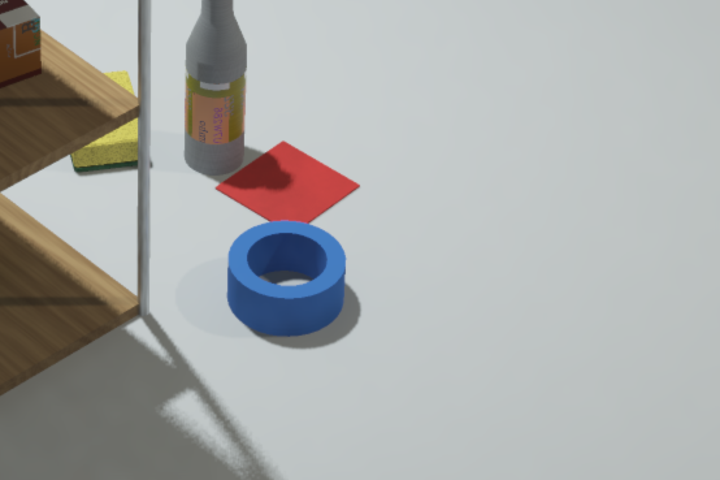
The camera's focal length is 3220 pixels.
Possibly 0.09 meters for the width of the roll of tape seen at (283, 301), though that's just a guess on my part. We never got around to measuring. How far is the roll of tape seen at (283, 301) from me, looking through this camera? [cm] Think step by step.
Real size: about 11.0 cm
Edges: (228, 279), (345, 279)
Size in pixels = 345 - 228 = 117 px
Distance = focal length * real size / size in pixels = 3220 * 11.0 / 117 = 302.7 cm
